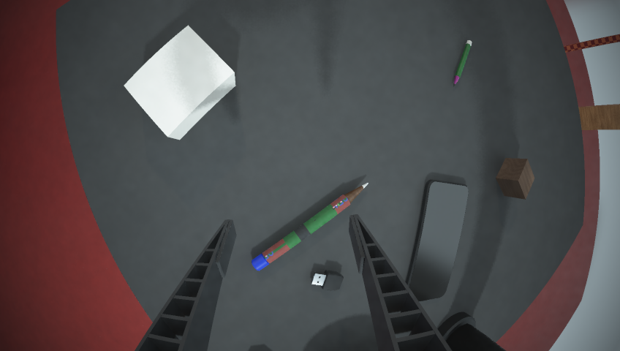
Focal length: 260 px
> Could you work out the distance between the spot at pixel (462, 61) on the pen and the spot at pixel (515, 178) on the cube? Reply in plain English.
About 17.1 centimetres apart.
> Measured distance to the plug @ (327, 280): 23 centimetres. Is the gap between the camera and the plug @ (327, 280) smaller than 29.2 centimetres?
Yes
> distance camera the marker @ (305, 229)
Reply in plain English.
It's 21.9 centimetres away.
